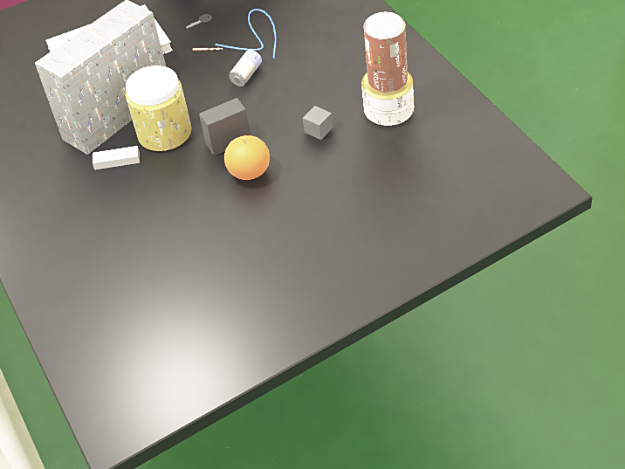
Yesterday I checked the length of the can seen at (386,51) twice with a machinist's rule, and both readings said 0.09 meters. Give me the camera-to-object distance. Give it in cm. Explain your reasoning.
True size ~ 9.0 cm, as given
Opposite edges: (384, 12), (387, 91)
Size in the image = sqrt((387 - 384)**2 + (91 - 12)**2) = 79 px
Focal length ~ 1060 px
Distance = focal length * true size / size in the image = 1060 * 9.0 / 79 = 120.8 cm
